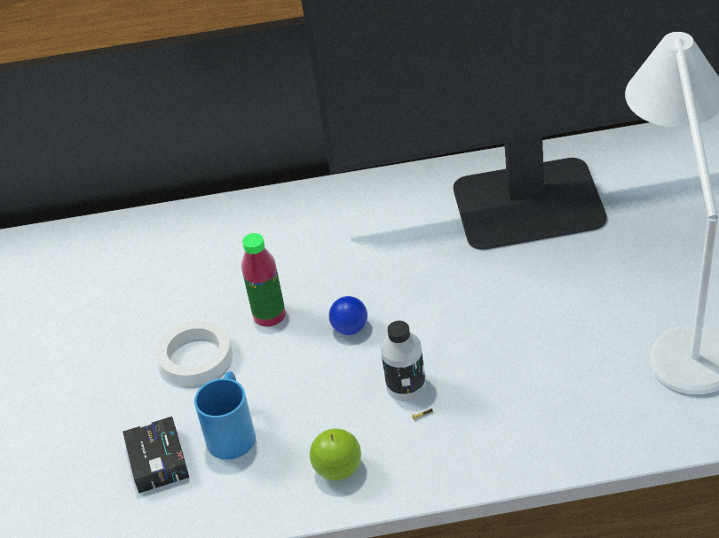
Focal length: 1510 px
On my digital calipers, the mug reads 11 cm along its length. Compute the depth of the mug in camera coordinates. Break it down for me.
True size ≈ 11.0 cm (as stated)
Endpoints: (214, 379), (236, 457)
Apparent size = √((236 − 214)² + (457 − 379)²) = 81 px
Depth = focal length × true size ÷ apparent size = 1510 × 11.0 ÷ 81 = 205.1 cm
